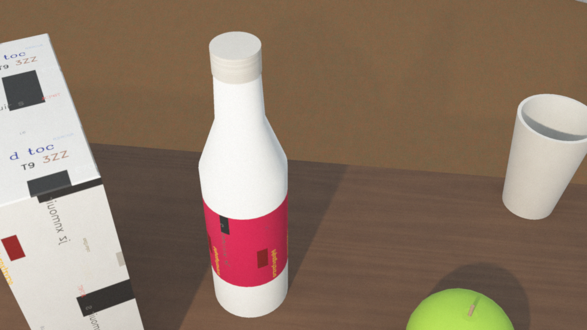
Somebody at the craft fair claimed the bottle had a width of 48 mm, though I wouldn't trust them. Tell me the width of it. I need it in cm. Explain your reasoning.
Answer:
Distance ≈ 41.7 cm
Endpoints: (199, 174), (287, 174)
Apparent size = 287 - 199 = 88 px
Focal length ≈ 630 px
Actual size = distance × apparent size / focal length = 41.7 × 88 / 630 = 5.8 cm
